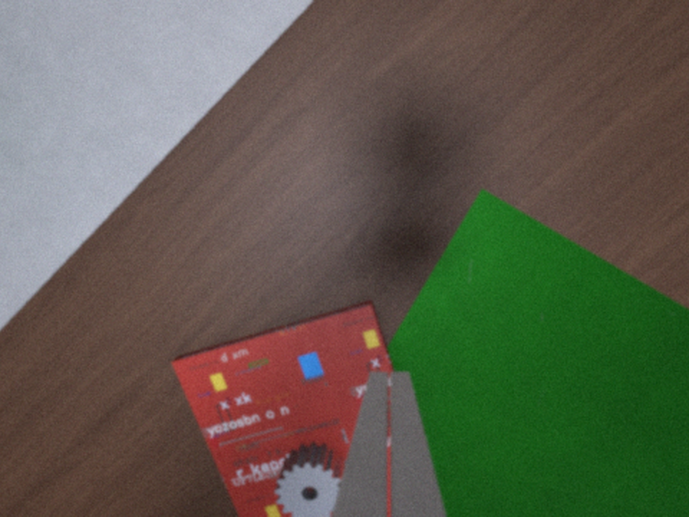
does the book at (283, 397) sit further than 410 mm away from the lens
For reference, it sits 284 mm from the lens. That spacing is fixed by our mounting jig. No
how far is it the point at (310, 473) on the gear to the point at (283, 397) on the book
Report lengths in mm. 54 mm
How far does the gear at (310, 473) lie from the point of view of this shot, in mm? 269 mm
